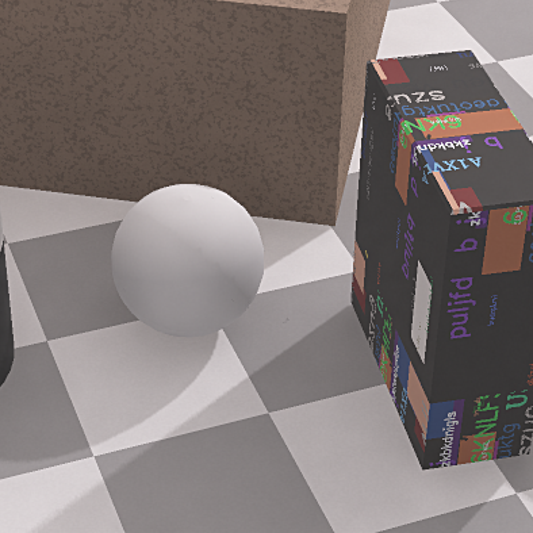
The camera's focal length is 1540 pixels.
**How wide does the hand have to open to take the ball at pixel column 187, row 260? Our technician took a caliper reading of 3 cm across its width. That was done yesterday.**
It's 3 cm, as stated.

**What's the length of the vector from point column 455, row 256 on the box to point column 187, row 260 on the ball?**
Straight line: 6.1 cm.

